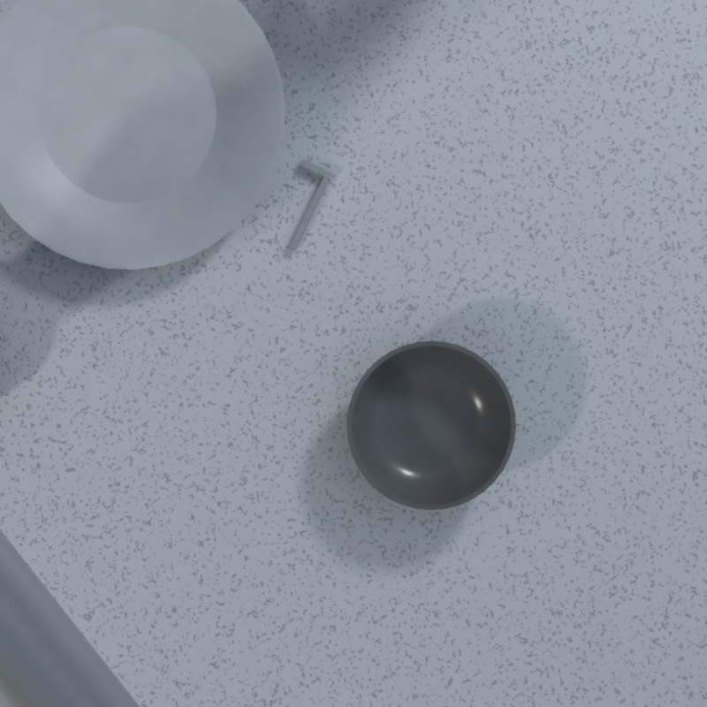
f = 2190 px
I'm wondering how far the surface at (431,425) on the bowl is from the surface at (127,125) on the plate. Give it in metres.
0.3 m

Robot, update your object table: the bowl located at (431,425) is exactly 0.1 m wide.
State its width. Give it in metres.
0.1 m

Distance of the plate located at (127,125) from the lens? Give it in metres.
1.3 m

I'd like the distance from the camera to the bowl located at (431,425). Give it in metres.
1.3 m

